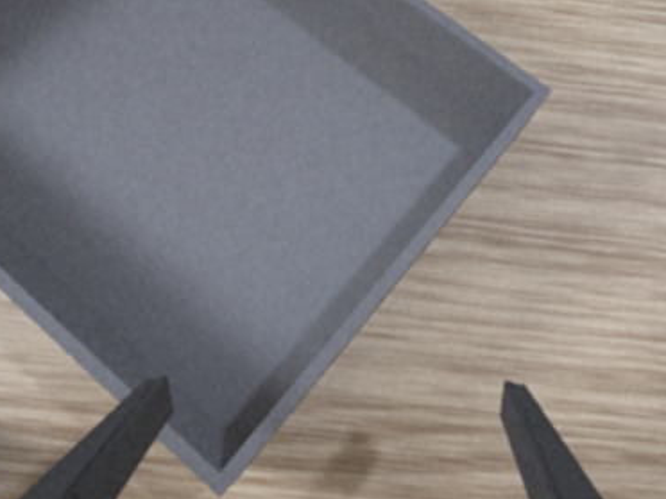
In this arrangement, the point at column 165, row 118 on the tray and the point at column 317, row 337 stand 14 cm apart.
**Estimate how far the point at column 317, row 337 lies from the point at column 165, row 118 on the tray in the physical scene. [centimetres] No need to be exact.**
14

